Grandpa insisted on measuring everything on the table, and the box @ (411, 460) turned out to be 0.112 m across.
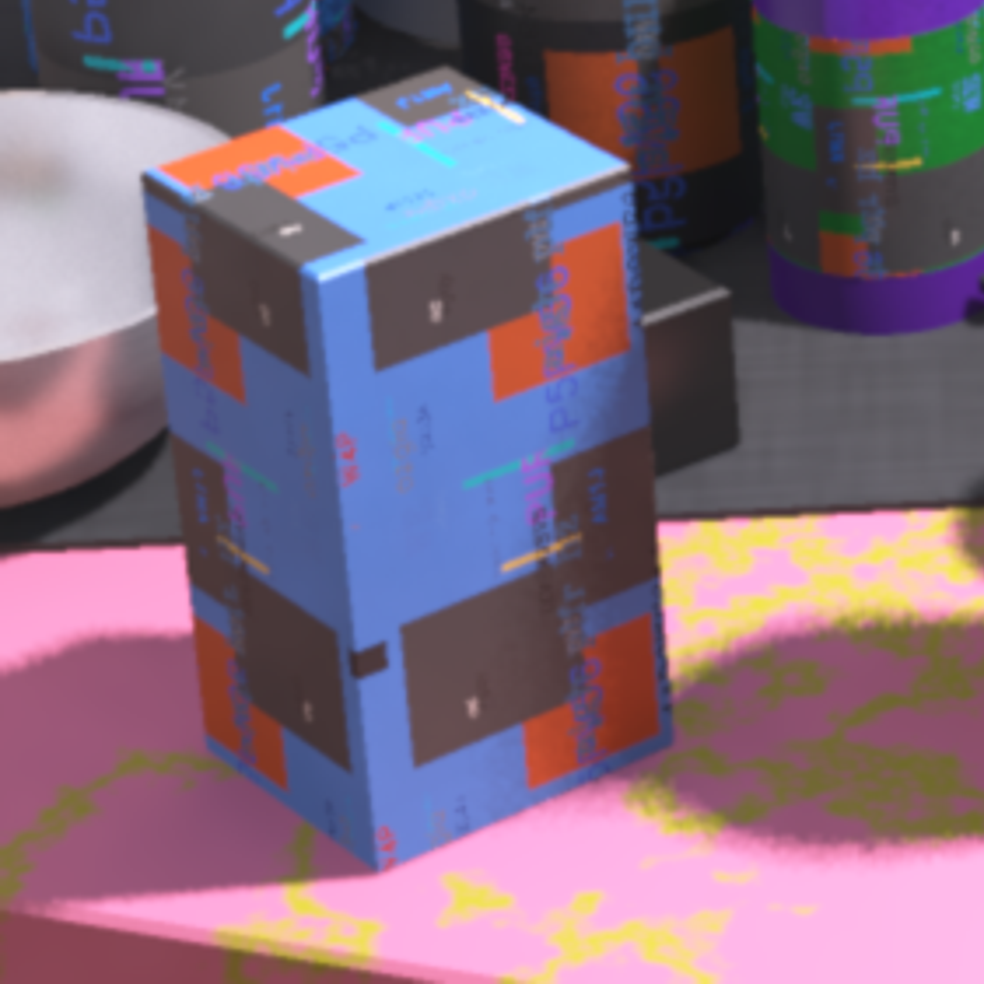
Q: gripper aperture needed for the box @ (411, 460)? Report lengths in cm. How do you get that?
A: True span = 11.2 cm, as given
So the width is 11.2 cm.
